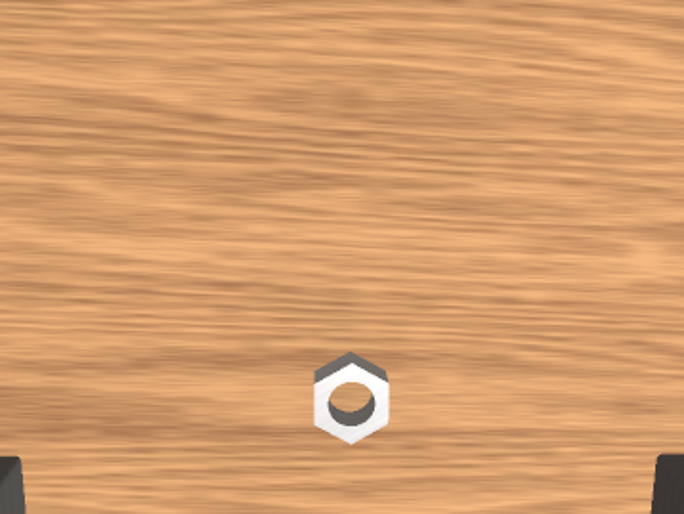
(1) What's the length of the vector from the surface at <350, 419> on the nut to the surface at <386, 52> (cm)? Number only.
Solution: 9.6
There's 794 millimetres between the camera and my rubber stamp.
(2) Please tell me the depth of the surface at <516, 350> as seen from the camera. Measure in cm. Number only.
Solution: 23.3
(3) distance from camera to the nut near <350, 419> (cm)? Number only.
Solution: 23
